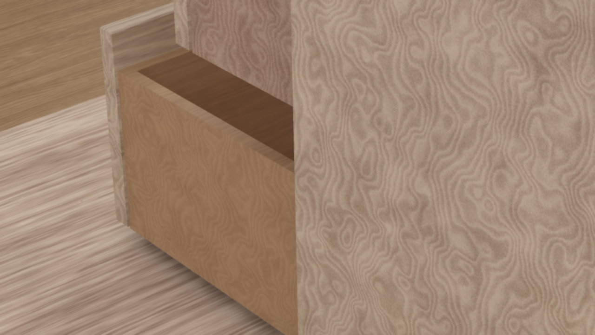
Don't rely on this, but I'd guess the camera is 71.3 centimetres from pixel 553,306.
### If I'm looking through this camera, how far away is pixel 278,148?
104.6 centimetres

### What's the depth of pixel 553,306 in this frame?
68.4 centimetres

